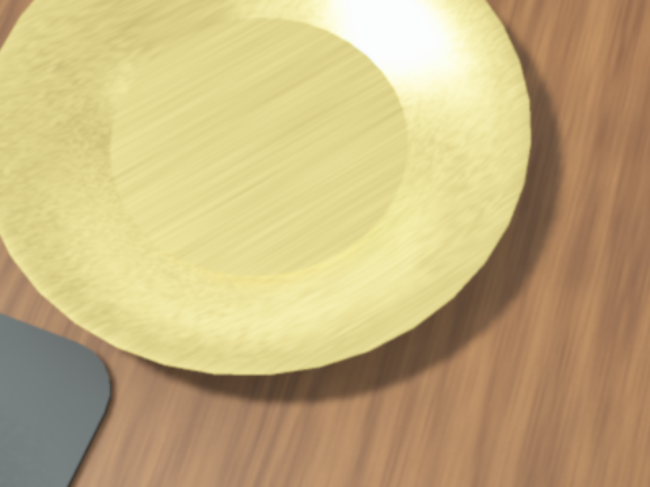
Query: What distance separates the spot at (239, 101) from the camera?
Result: 15.2 in.
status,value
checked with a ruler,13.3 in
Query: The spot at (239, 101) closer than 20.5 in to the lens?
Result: Yes.
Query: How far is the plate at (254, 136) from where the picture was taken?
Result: 13.1 in.
